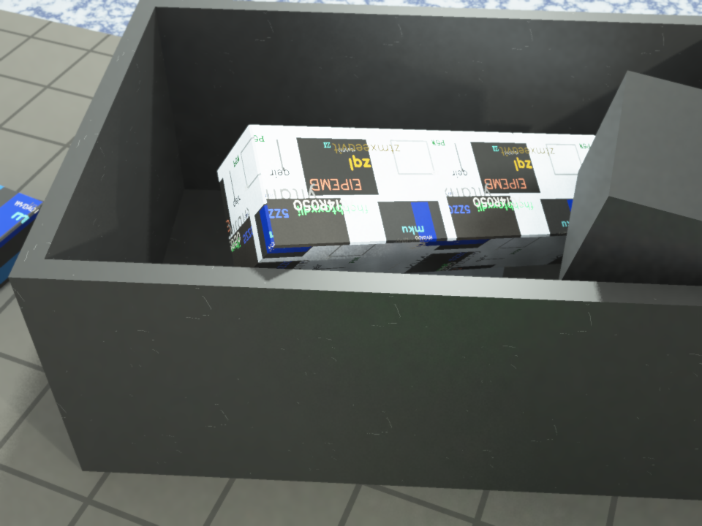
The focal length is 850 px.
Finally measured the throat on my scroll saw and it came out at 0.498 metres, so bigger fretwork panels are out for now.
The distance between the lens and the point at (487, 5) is 2.483 metres.
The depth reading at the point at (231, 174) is 0.32 metres.
